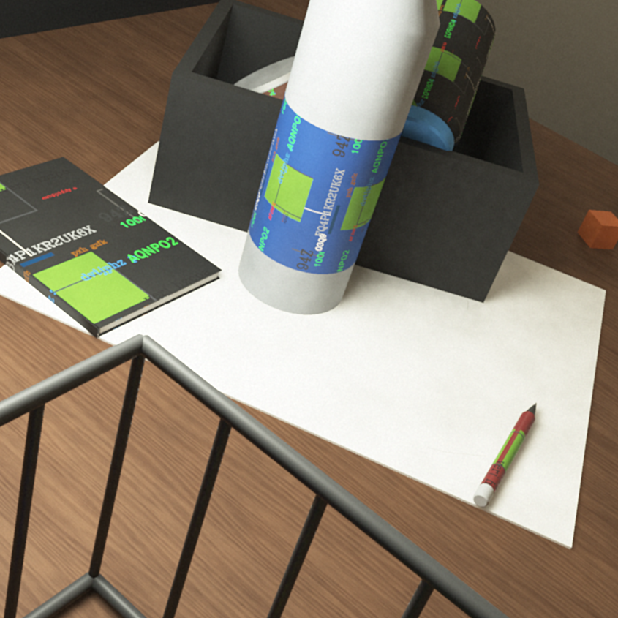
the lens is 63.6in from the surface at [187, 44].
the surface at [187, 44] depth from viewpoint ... 63.6in
